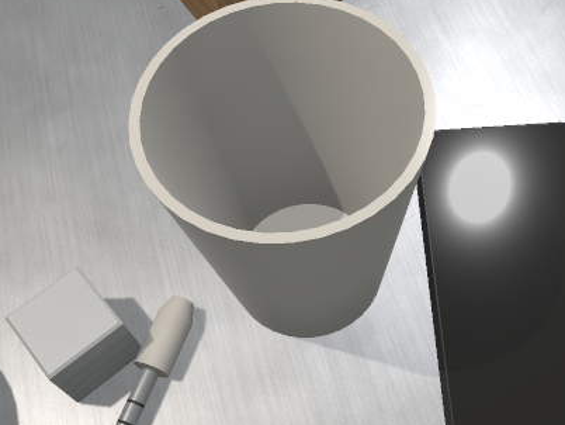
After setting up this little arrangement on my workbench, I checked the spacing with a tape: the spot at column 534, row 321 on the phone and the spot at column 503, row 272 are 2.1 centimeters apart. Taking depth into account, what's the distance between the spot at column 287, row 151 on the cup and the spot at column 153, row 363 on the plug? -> 8.6 centimeters
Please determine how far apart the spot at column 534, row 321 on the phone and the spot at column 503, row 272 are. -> 2.1 centimeters
